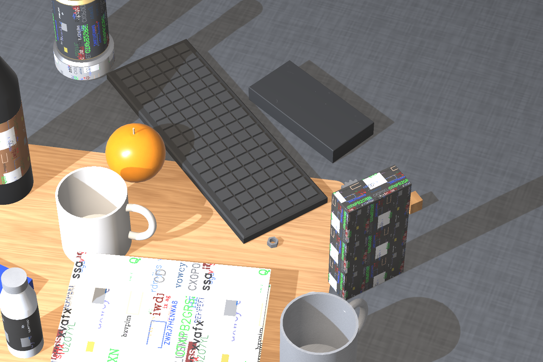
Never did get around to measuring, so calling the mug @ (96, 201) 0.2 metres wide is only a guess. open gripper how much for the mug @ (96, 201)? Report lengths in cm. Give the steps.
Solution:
Depth ~ 211.3 cm
Edge pixels: (58, 218), (142, 206)
Span in pixels = sqrt((142 - 58)**2 + (218 - 206)**2) = 85 px
Focal length ~ 1700 px
Actual span = depth * span in pixels / focal length = 211.3 * 85 / 1700 = 10.6 cm
